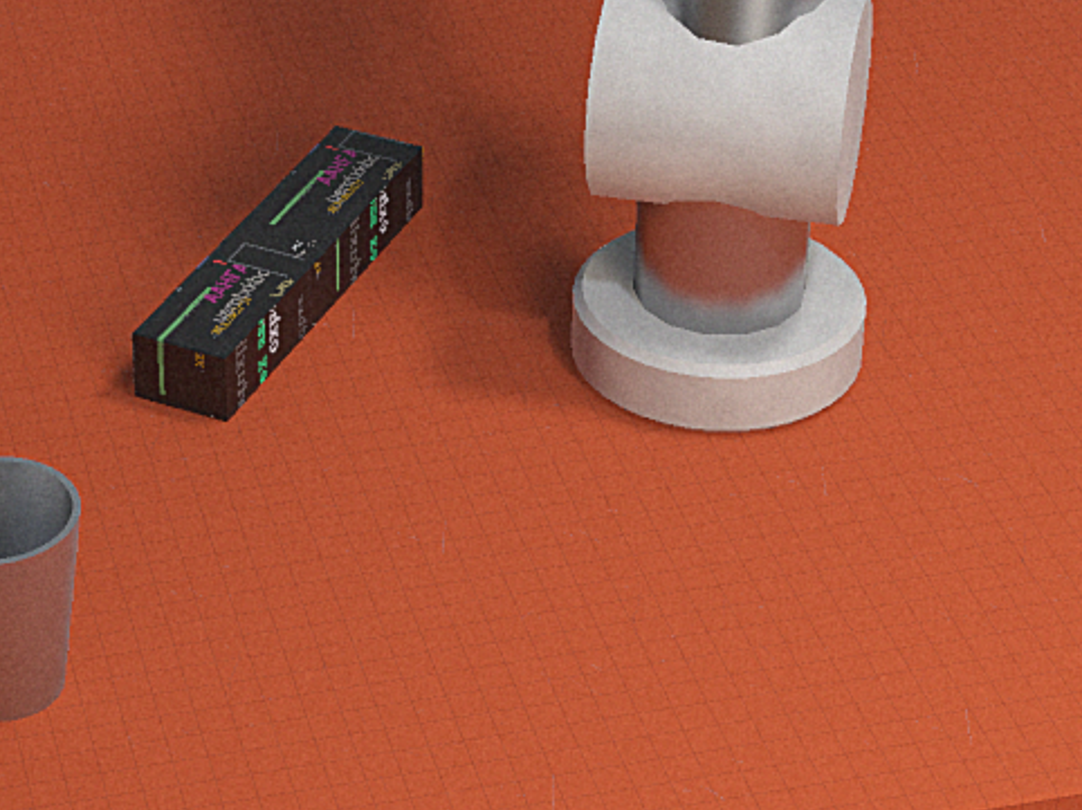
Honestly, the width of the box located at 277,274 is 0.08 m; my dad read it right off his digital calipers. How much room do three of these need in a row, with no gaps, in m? 0.24 m
